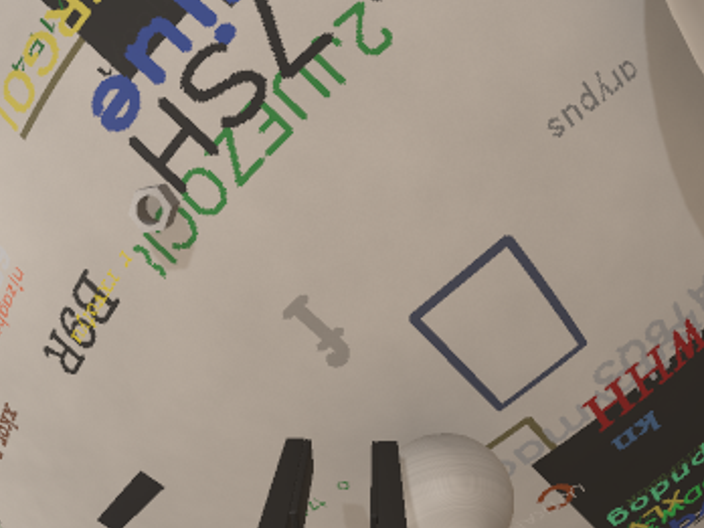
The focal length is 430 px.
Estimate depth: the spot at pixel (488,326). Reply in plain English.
It's about 0.134 metres away.
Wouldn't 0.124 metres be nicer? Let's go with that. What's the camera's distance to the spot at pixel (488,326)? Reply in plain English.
The camera is 0.134 metres from the spot at pixel (488,326).
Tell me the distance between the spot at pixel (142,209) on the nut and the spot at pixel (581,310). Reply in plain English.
approx 0.145 metres
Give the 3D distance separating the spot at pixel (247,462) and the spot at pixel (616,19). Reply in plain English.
Somewhere around 0.203 metres.
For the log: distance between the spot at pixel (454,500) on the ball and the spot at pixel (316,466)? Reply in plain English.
Close to 0.065 metres.
